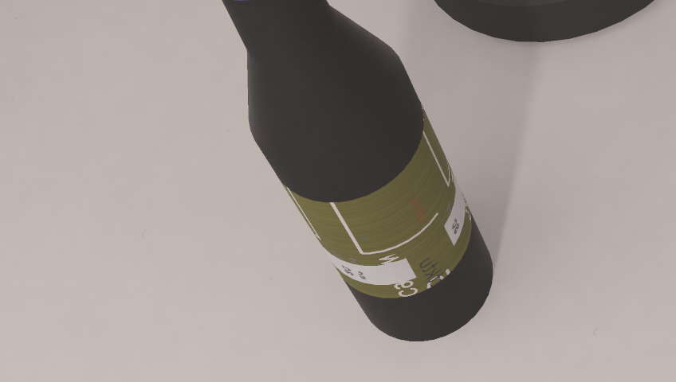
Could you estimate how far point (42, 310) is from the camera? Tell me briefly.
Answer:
70.8 centimeters, roughly.
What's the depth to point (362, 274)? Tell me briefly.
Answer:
That's 59.3 centimeters.
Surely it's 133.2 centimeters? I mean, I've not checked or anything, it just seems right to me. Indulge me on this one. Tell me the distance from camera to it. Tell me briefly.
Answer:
Point (362, 274) sits about 59.3 centimeters away.
